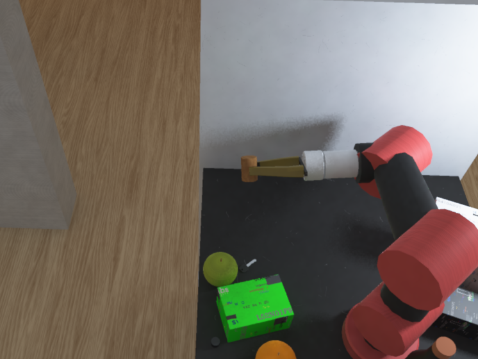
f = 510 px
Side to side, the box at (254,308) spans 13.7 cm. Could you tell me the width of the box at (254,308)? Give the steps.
Physical size ~ 13.7 cm (given)
No estimate is needed, so the answer is 13.7 cm.
